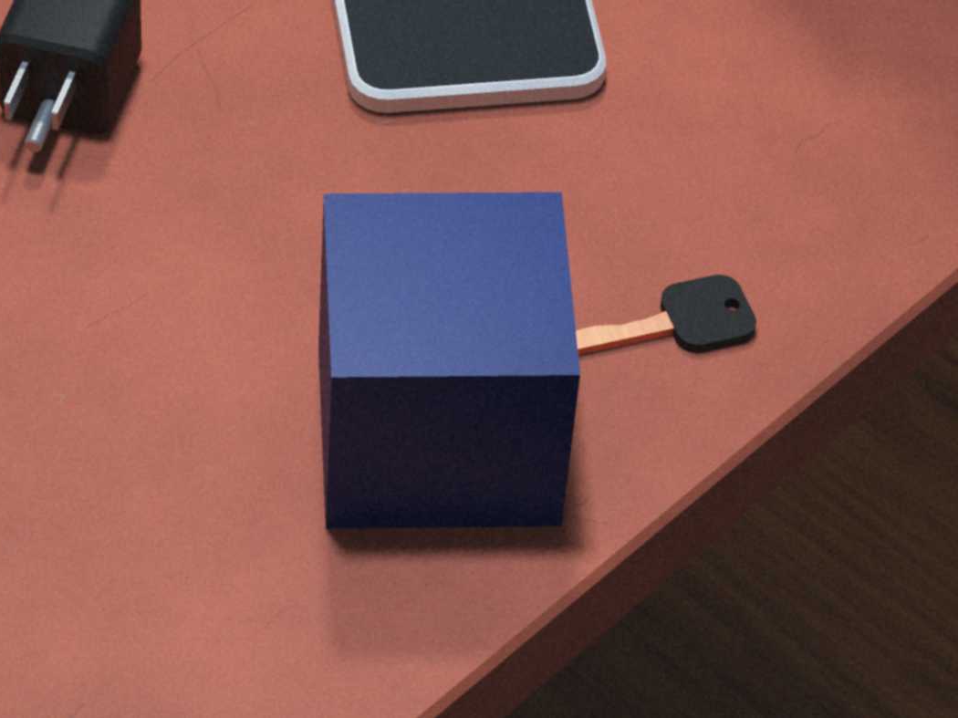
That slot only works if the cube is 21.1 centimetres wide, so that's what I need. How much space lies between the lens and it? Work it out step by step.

Physical span ≈ 6.2 cm
Edge pixels: (318, 361), (577, 359)
Apparent span = √((577 − 318)² + (361 − 359)²) = 259 px
Focal length ≈ 3520 px
Distance from the camera = focal length × physical span ÷ apparent span = 3520 × 6.2 ÷ 259 = 84.3 cm
